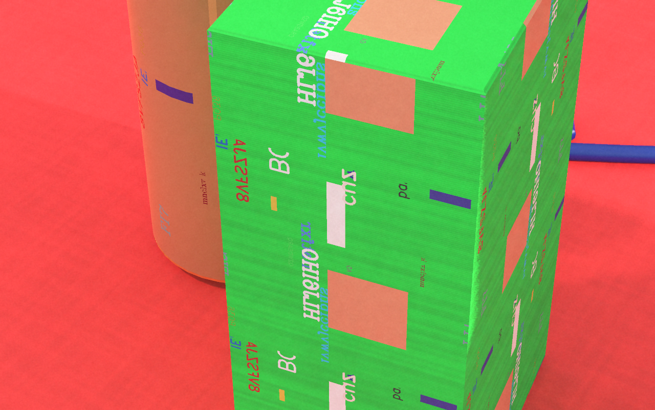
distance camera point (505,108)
31.6 cm.
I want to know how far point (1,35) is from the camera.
60.5 cm.
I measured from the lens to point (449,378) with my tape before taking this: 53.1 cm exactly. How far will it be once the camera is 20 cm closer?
33.1 cm.
